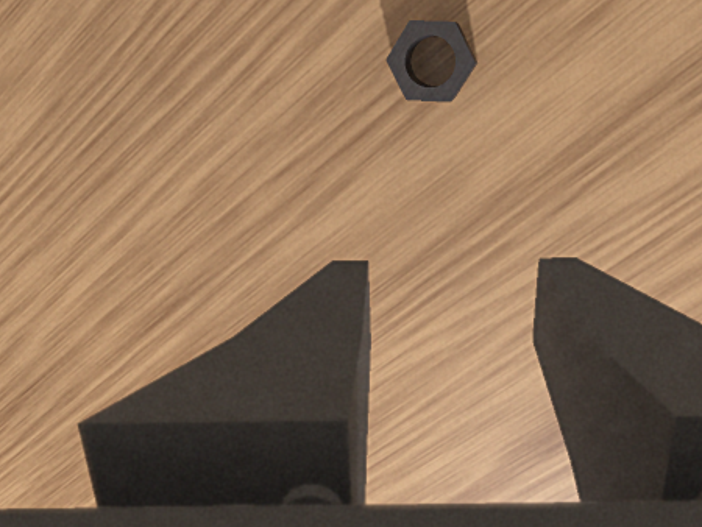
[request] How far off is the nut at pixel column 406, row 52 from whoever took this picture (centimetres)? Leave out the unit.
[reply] 16
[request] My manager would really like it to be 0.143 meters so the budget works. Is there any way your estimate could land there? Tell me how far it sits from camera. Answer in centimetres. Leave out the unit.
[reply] 16
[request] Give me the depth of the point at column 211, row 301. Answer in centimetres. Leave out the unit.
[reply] 20.6
